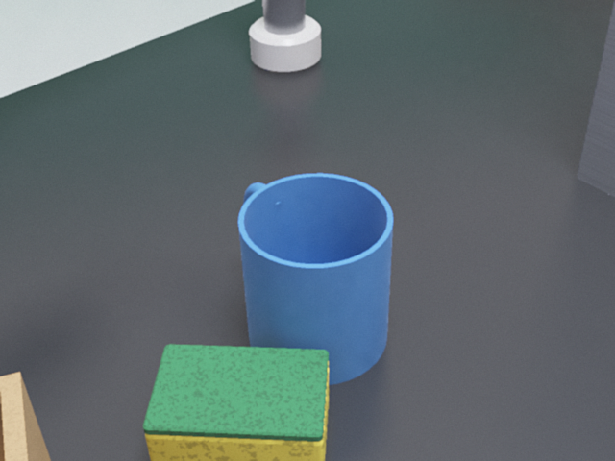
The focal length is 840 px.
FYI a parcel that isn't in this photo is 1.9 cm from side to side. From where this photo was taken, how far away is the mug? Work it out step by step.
Real size ≈ 8.4 cm
Edges: (244, 279), (389, 279)
Size in the image = 389 - 244 = 145 px
Distance from the camera = focal length · real size / size in the image = 840 · 8.4 / 145 = 48.7 cm
